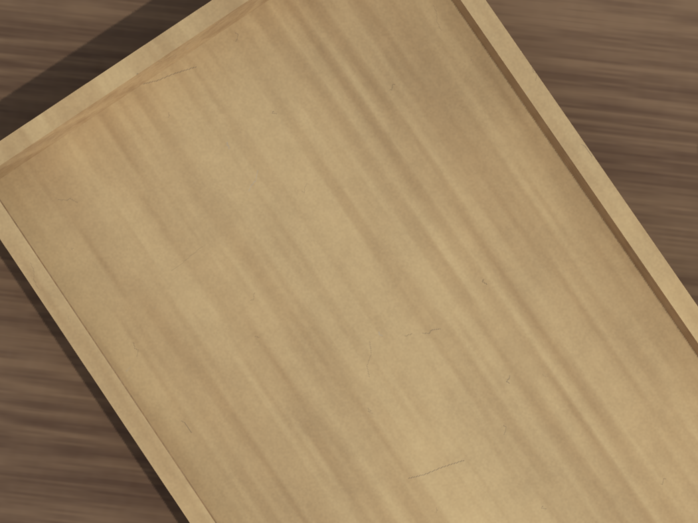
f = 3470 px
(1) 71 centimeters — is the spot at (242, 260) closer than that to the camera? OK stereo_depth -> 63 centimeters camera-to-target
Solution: Yes.
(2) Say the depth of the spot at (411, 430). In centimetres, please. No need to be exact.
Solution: Approx. 63 centimeters.
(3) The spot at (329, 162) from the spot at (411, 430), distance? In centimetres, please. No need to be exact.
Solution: Approx. 5 centimeters.
